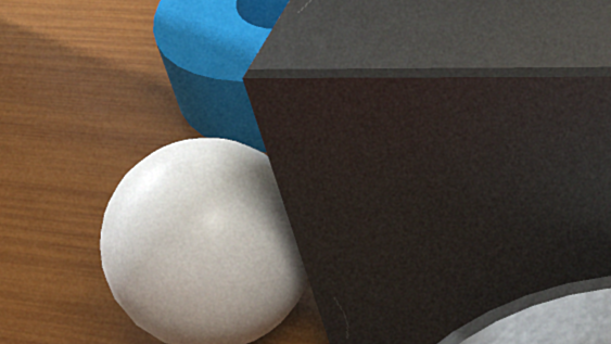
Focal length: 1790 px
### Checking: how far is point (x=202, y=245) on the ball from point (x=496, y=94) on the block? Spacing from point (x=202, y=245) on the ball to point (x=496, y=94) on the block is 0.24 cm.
I think there's been a mix-up: it looks like 6.5 cm, not 0.24 cm.

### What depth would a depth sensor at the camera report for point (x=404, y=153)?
29.6 cm

